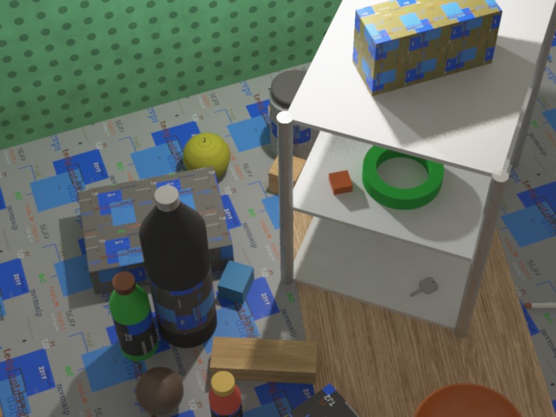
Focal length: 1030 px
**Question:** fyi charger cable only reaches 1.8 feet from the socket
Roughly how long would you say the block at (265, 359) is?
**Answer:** 0.5 feet

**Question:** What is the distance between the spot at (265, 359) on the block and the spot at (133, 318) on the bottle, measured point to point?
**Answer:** 0.6 feet

